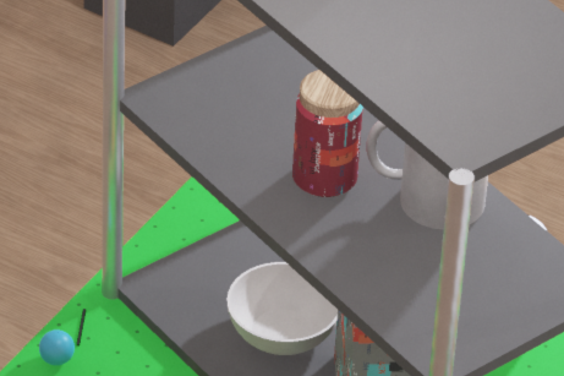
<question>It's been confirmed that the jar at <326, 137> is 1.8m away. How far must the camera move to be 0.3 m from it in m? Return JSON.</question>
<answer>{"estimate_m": 1.5}</answer>
